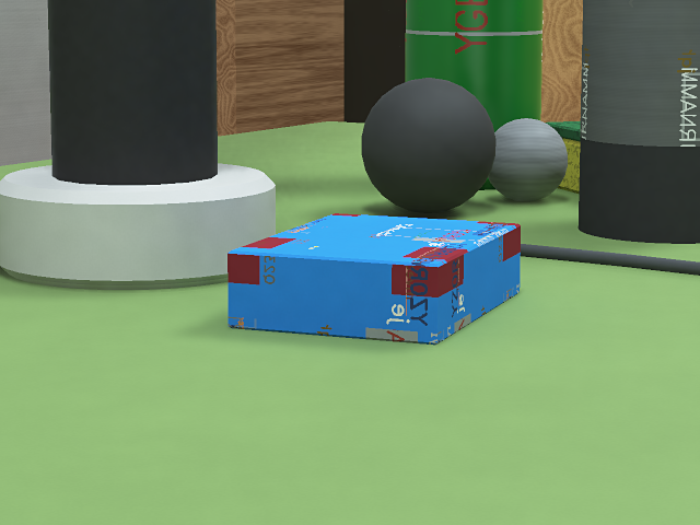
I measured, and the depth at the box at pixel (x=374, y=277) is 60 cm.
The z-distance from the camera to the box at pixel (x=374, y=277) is 60 cm.
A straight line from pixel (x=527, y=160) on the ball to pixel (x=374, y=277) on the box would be 33 cm long.
